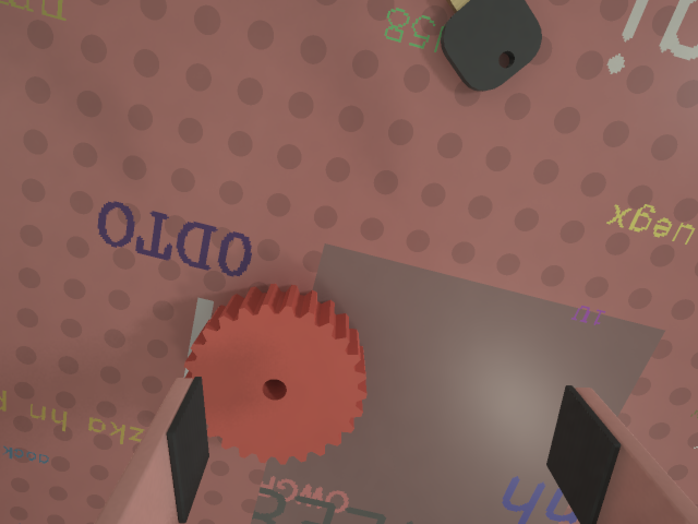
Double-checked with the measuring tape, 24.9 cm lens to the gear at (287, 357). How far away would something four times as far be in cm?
99.6

